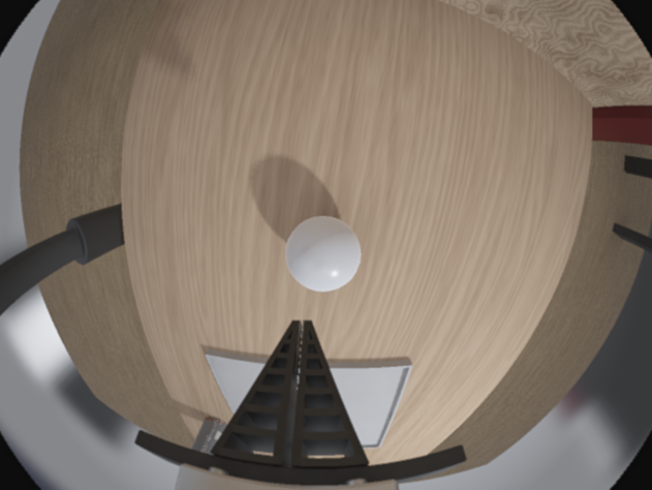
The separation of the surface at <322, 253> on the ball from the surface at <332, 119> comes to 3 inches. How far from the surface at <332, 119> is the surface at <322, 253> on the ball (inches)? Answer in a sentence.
You said it's 3 inches.
